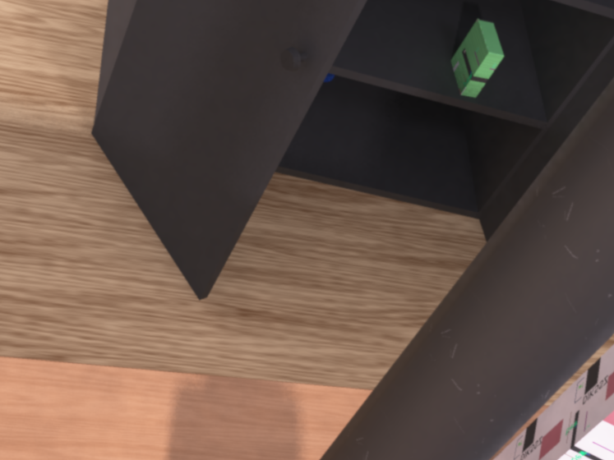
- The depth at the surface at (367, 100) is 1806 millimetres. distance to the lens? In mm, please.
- 1806 millimeters, as you mentioned.
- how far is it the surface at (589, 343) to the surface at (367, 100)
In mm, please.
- Straight line: 1465 millimeters.
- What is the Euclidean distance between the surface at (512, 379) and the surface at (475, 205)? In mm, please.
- Straight line: 1392 millimeters.
